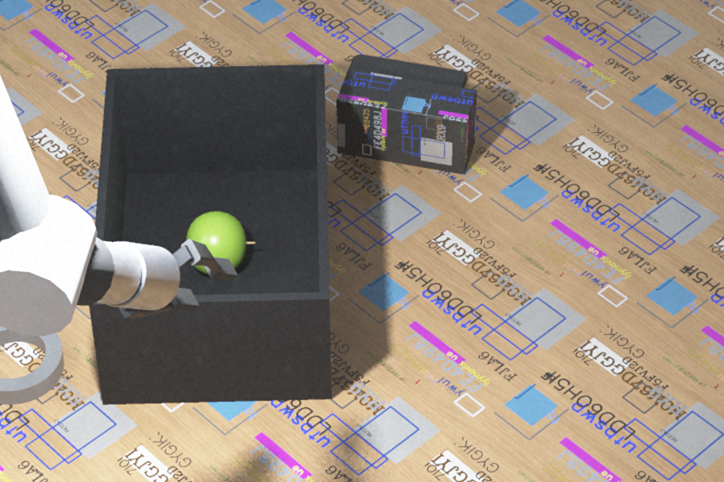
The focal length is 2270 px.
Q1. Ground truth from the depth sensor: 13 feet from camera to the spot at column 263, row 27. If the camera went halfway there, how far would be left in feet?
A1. 6.5 feet

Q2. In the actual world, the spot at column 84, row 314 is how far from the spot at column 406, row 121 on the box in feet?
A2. 2 feet

